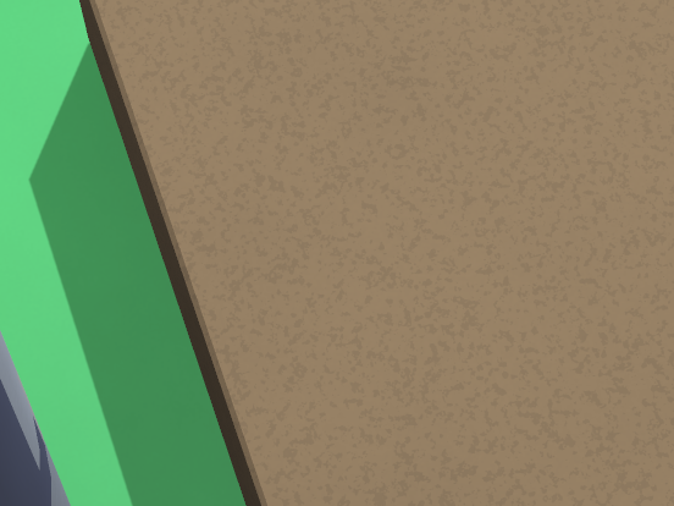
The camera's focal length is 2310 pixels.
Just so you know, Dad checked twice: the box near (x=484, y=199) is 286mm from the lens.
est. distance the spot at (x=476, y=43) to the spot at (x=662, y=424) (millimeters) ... 56
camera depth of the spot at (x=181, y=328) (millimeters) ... 322
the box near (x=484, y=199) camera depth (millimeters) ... 286
